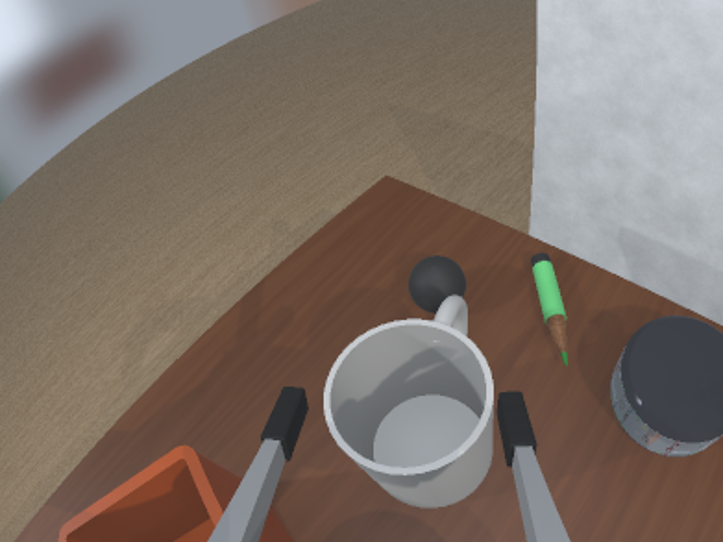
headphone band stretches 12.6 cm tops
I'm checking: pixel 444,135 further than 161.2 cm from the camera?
yes

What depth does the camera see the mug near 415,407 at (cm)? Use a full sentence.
Relative to the camera, the mug near 415,407 sits at a depth of 25.4 cm.

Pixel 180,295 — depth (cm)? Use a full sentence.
The distance from the camera to pixel 180,295 is 162.8 cm.

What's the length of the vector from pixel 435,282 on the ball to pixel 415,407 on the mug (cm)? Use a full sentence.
The segment joining pixel 435,282 on the ball and pixel 415,407 on the mug has a length of 8.1 cm.

